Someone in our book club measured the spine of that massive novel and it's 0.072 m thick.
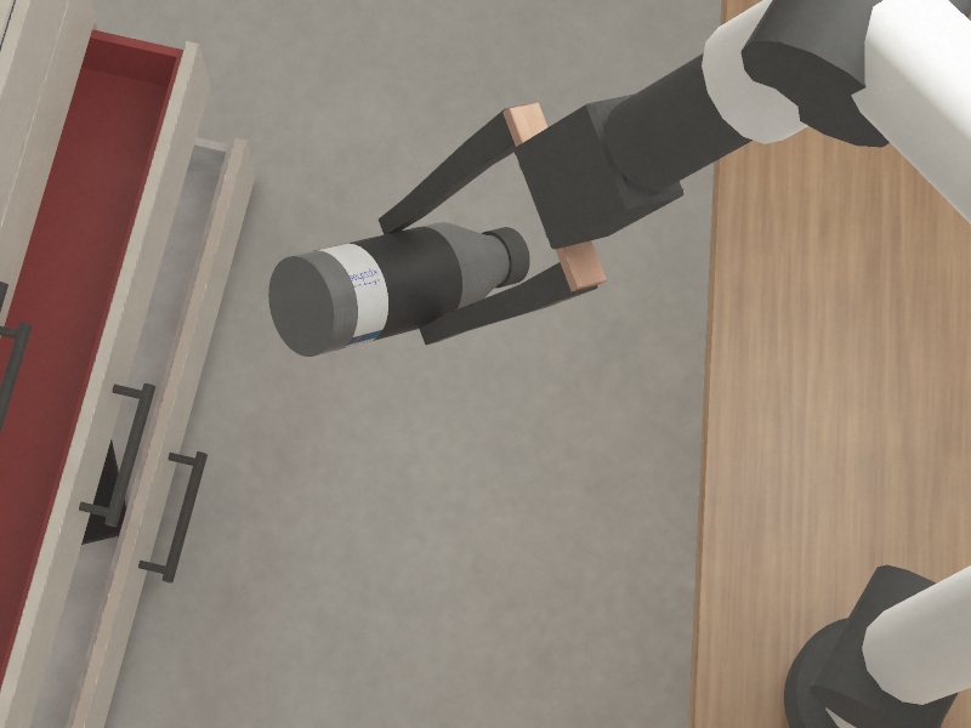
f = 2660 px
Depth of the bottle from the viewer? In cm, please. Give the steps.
Real span ≈ 4.9 cm
Endpoints: (387, 234), (412, 331)
Span in pixels = √((412 - 387)² + (331 - 234)²) = 100 px
Depth = focal length × real span / span in pixels = 2660 × 4.9 / 100 = 130.3 cm
